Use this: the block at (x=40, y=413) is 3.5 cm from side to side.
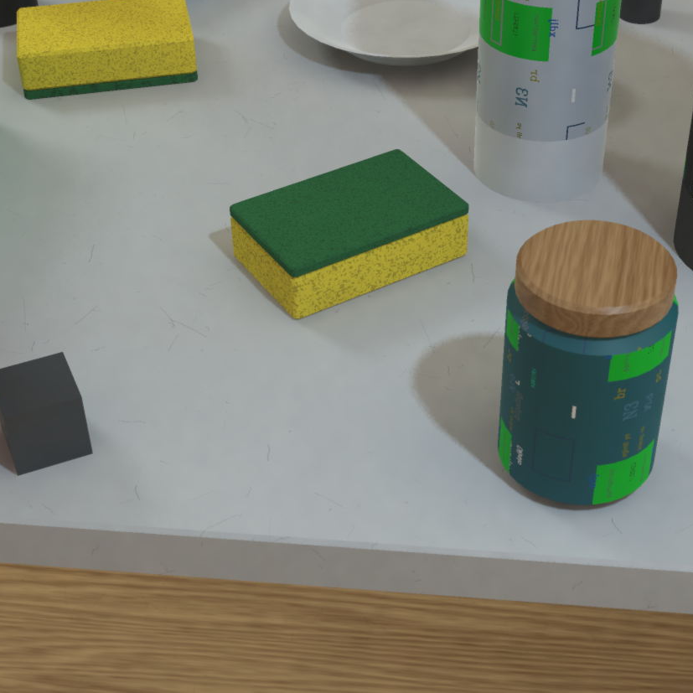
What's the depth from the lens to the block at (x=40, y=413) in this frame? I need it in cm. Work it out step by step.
Actual size ≈ 3.5 cm (your figure)
Opposite edges: (1, 424), (82, 402)
Apparent size = sqrt((82 - 1)^2 + (424 - 402)^2) = 84 px
Focal length ≈ 1340 px
Distance = focal length * actual size / apparent size = 1340 * 3.5 / 84 = 55.8 cm
